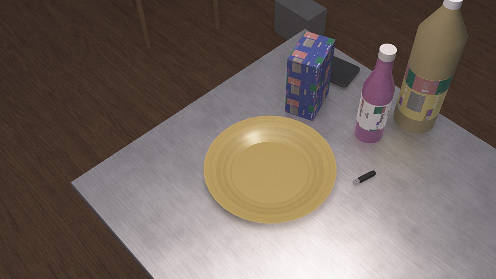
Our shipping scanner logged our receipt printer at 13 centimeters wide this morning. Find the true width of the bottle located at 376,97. 5.8 centimeters
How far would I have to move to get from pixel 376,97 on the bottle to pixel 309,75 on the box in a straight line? 14 centimeters
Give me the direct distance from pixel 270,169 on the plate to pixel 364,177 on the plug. 18.6 centimeters
